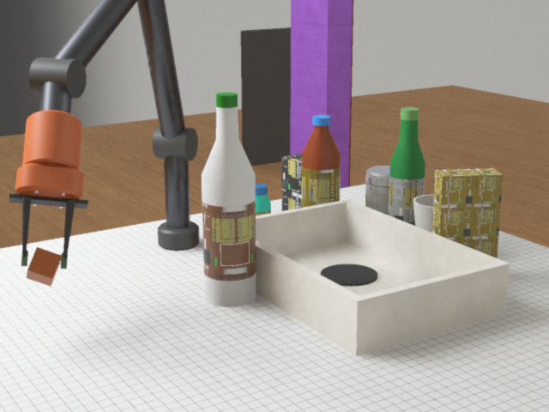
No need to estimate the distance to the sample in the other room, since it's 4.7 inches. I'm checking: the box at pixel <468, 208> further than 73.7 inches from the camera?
No
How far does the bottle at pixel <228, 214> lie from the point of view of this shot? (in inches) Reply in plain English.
Depth: 49.9 inches.
